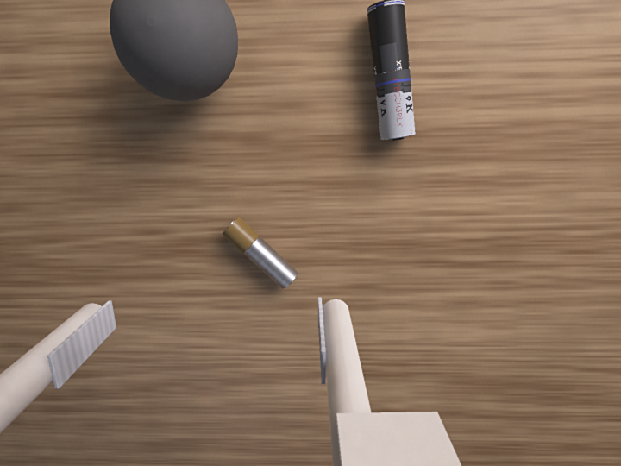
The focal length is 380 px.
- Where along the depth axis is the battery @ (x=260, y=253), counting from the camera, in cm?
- 22.2 centimetres
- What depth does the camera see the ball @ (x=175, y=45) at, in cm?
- 15.6 centimetres
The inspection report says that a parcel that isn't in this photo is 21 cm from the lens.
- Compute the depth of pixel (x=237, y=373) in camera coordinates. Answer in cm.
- 26.2 centimetres
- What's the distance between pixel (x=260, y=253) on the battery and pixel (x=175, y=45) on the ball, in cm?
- 11.5 centimetres
